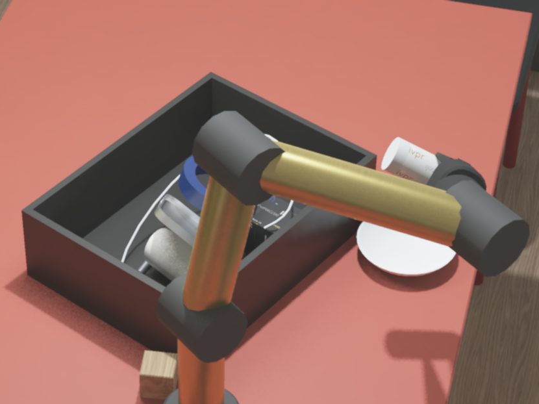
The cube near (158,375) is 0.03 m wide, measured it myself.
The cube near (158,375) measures 0.03 m across.
